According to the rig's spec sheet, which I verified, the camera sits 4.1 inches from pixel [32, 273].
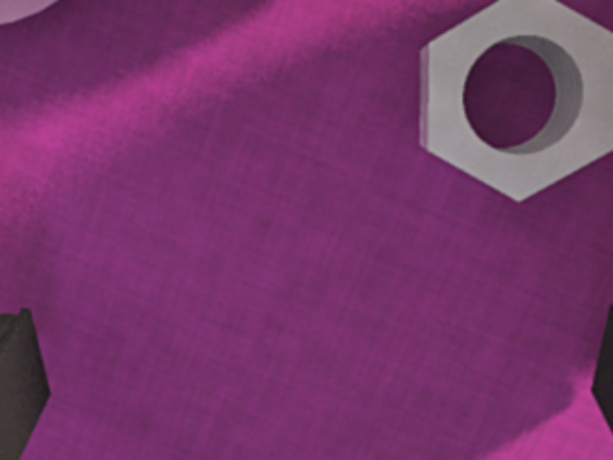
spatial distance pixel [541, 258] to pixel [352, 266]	1 inch
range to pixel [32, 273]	4.1 inches
